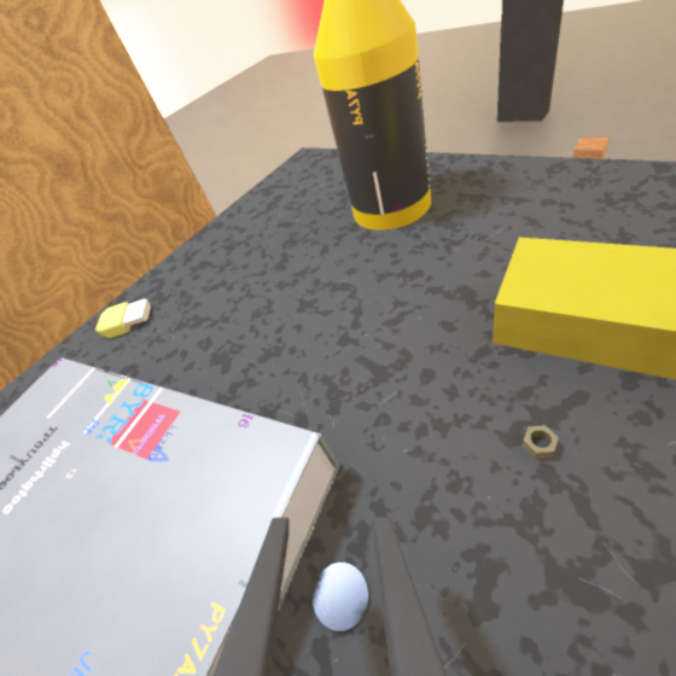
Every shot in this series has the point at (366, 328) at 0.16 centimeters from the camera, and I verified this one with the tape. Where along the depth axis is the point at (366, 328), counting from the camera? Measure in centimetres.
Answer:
It looks closer to 25.9 centimeters, so I'd double-check that 0.16 centimeters.
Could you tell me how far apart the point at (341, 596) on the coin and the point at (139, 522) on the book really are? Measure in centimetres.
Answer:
Approx. 9.2 centimeters
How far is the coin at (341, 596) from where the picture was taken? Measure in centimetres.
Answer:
Approx. 16 centimeters
